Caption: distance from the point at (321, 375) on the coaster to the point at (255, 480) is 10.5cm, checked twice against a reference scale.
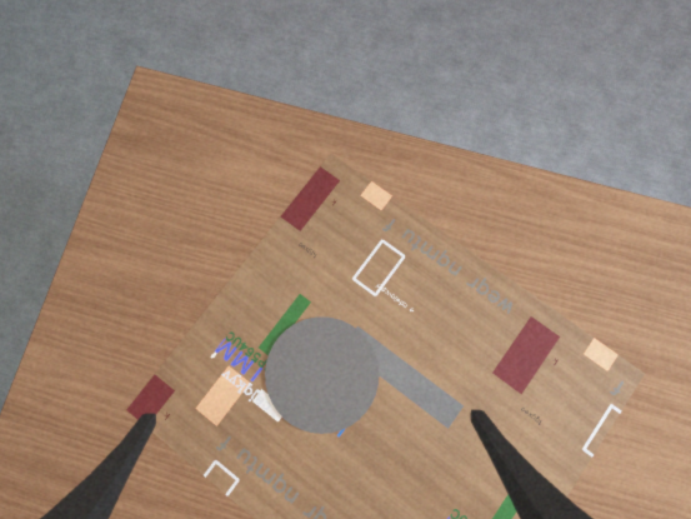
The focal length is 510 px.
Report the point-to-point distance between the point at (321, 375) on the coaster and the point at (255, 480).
10.5cm
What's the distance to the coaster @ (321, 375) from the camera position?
44.8cm
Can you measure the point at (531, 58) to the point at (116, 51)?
126.3cm
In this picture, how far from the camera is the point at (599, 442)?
44.4cm
